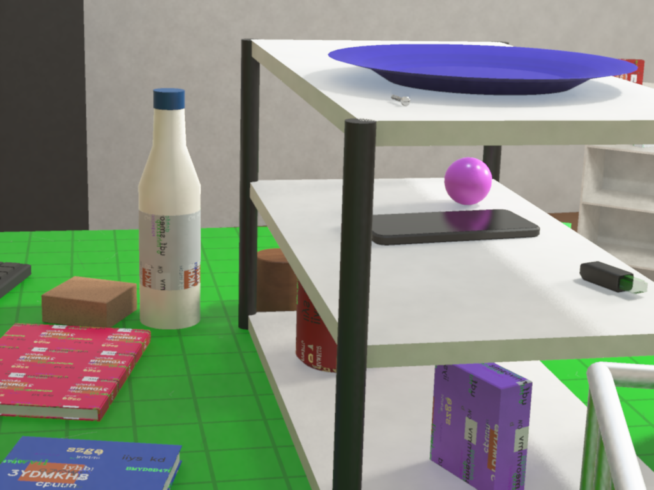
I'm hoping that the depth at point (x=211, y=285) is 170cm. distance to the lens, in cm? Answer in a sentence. The camera is 130.4 cm from point (x=211, y=285).
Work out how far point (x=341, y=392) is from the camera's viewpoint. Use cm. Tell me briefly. Maybe 69.9 cm.
